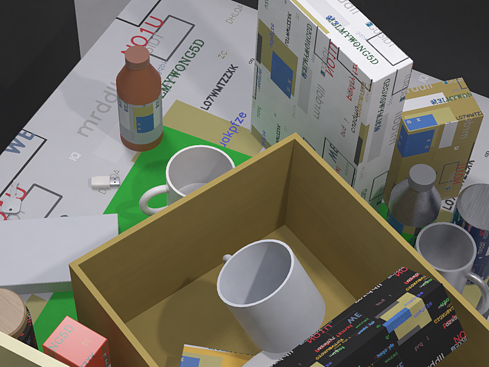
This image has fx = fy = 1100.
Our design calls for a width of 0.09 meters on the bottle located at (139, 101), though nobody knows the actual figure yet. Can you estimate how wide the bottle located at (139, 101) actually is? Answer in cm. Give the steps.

Depth: about 137.0 cm
Endpoints: (117, 99), (161, 97)
Size in the image = sqrt((161 - 117)^2 + (99 - 97)^2) = 44 px
Actual size = depth * size in the image / focal length = 137.0 * 44 / 1100 = 5.5 cm
